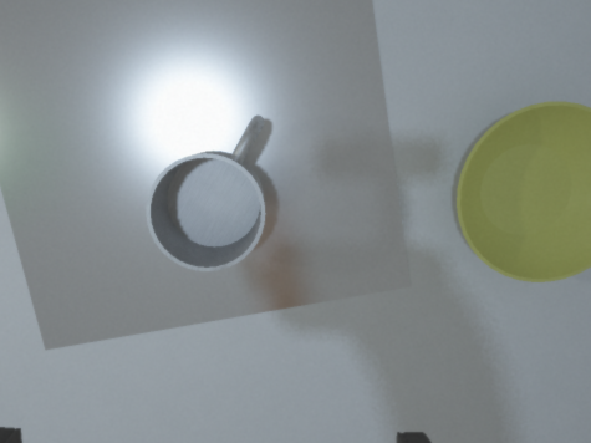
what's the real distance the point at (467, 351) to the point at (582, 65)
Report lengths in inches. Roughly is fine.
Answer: 10
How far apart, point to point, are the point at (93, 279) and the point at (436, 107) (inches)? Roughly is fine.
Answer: 13
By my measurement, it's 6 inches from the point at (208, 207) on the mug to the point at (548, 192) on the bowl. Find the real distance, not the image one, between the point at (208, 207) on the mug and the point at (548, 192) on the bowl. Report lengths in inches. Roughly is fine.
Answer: 6
